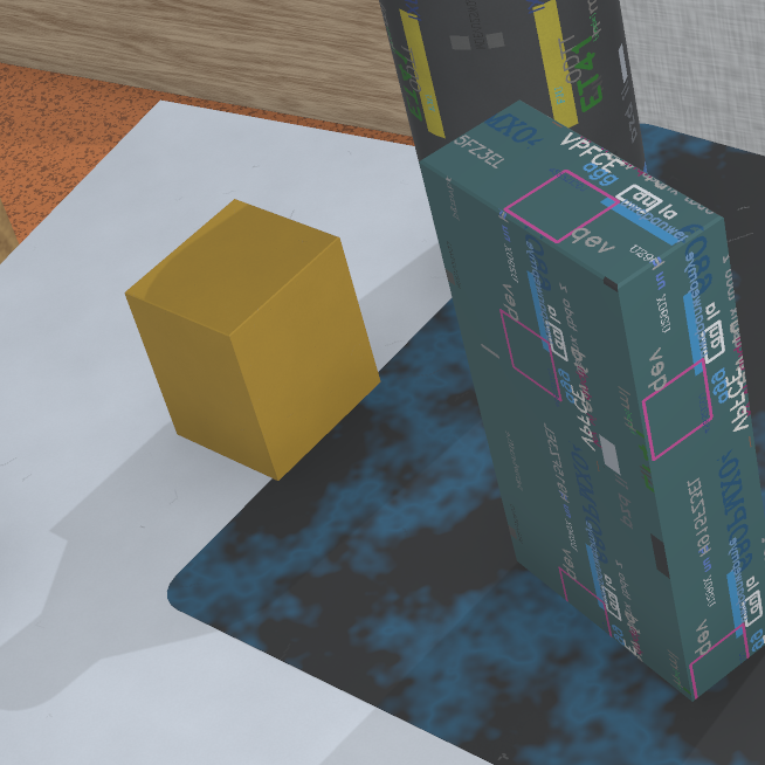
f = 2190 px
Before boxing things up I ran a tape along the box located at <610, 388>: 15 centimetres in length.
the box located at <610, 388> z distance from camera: 48.7 centimetres
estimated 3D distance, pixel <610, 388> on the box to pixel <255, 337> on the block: 15 centimetres
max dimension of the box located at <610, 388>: 15 centimetres
